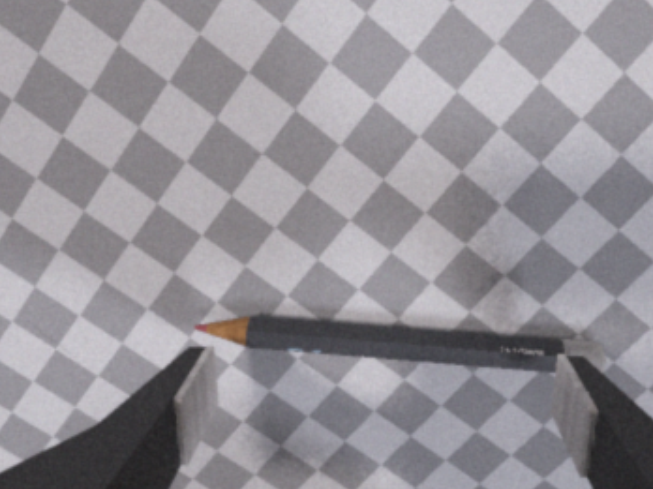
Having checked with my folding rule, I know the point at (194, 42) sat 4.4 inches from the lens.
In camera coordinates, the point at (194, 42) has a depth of 4.4 inches.
